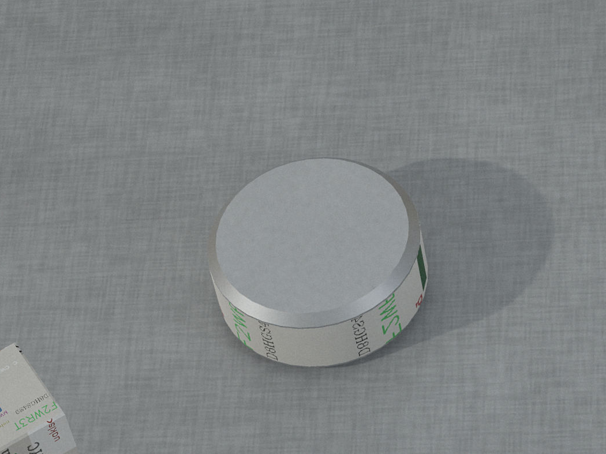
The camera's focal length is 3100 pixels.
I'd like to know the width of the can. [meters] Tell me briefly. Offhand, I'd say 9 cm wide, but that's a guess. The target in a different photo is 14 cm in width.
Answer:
The width across the can works out to 0.08 m.
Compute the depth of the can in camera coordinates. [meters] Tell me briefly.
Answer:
The z-distance from the camera to the can is 1.21 m.
